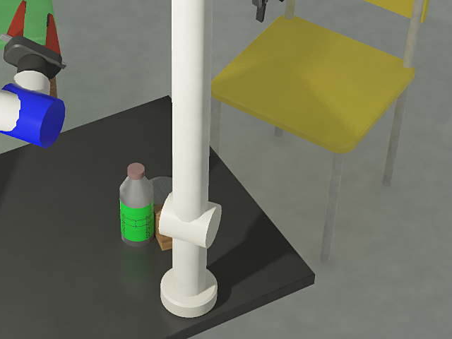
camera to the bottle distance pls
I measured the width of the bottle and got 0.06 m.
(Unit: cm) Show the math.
Actual size ≈ 6.0 cm (as stated)
Endpoints: (120, 205), (153, 204)
Size in the image = sqrt((153 - 120)^2 + (205 - 204)^2) = 33 px
Focal length ≈ 1210 px
Distance from the camera = focal length * actual size / size in the image = 1210 * 6.0 / 33 = 220.0 cm
